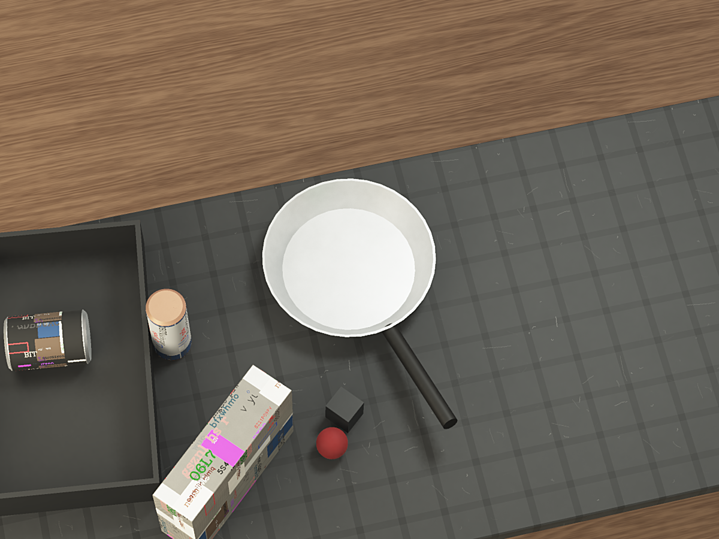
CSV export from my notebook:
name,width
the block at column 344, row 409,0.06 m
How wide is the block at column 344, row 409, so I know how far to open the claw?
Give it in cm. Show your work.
Real span = 6.0 cm, as given
There's nothing to calculate: the width is 6.0 cm.
